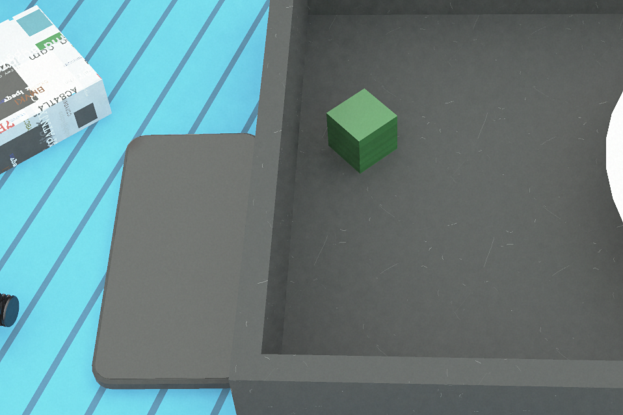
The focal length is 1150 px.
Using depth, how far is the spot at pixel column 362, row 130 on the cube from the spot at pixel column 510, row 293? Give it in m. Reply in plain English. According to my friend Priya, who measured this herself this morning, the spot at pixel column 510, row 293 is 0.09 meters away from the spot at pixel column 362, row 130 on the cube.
Straight line: 0.09 meters.
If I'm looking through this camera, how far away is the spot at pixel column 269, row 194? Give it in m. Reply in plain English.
0.41 meters.
